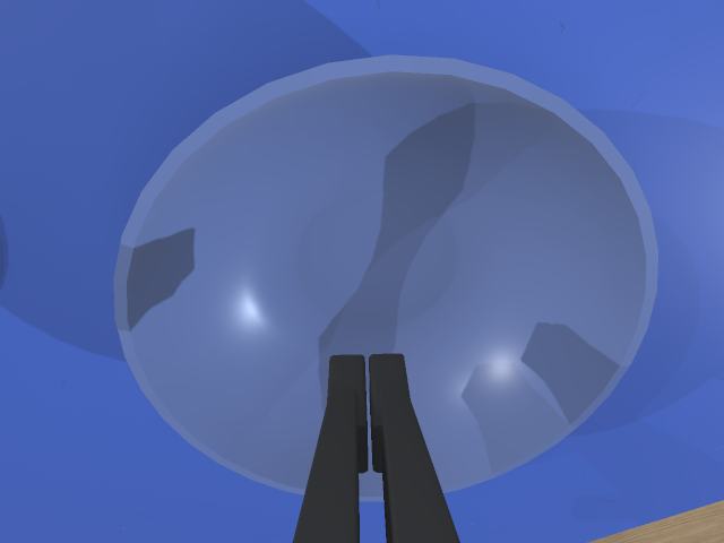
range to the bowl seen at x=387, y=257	0.161 metres
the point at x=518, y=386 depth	0.163 metres
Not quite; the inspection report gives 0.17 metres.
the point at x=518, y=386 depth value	0.17 metres
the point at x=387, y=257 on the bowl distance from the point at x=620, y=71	0.094 metres
